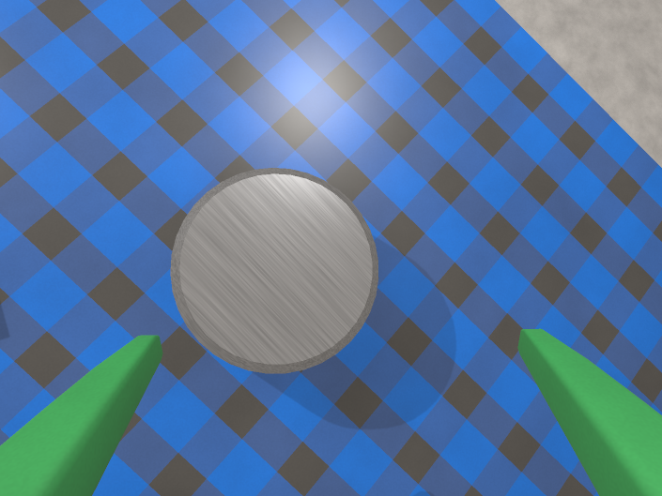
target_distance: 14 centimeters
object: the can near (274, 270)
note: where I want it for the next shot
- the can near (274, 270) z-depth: 18 centimeters.
